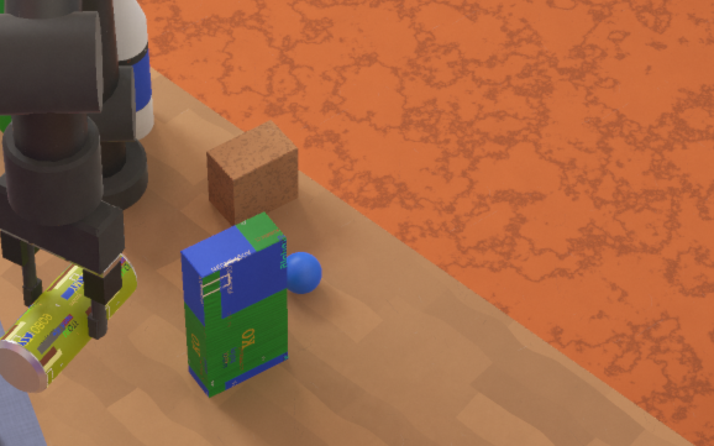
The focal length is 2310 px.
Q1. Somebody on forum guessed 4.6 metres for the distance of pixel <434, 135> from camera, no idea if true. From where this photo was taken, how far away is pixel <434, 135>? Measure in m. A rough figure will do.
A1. 3.5 metres

